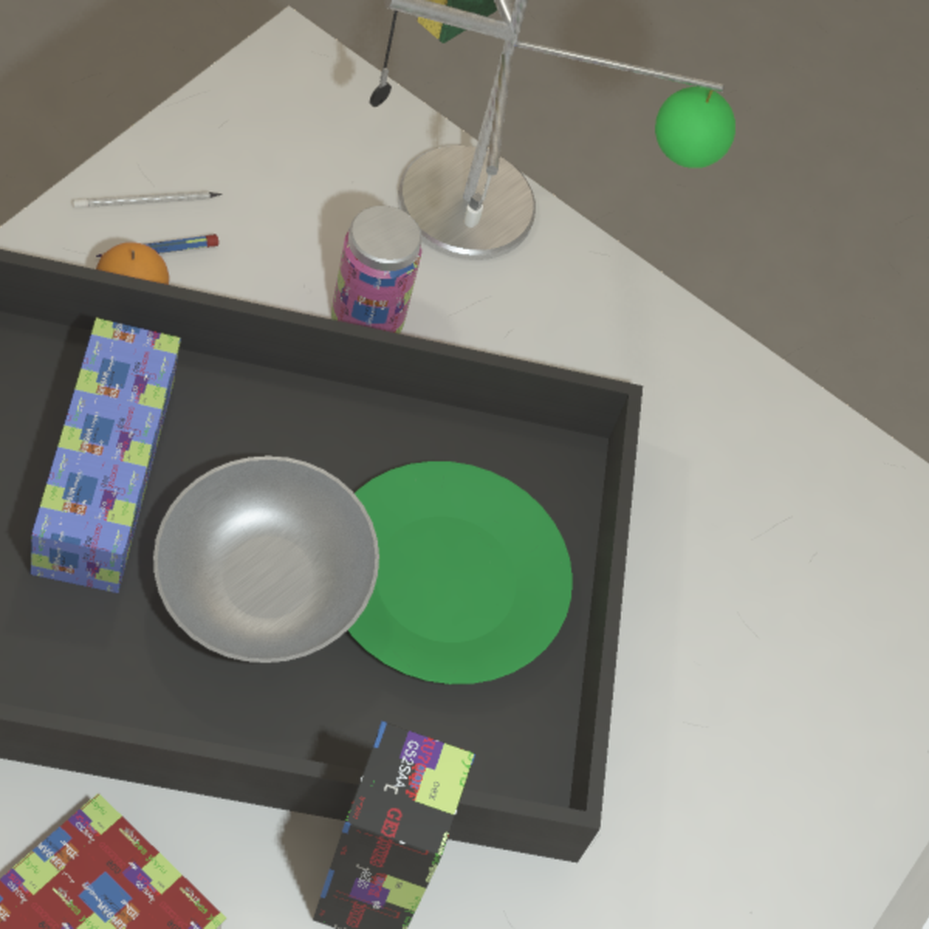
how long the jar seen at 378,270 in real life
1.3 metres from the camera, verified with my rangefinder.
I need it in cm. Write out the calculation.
Depth = 130.0 cm (from the question)
Opposite edges: (366, 326), (391, 207)
Size in pixels = √((391 − 366)² + (326 − 207)²) = 122 px
Focal length ≈ 1860 px
Real size = depth × size in pixels ÷ focal length = 130.0 × 122 ÷ 1860 = 8.5 cm
